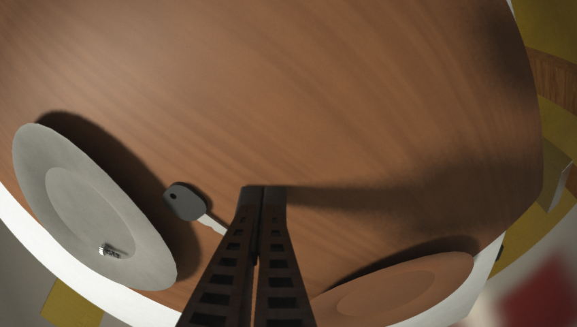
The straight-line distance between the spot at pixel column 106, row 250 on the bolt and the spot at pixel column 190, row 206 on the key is 111 mm.
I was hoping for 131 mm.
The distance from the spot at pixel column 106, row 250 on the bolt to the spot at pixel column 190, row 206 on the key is 111 mm.
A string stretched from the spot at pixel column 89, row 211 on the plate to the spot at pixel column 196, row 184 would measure 101 mm.
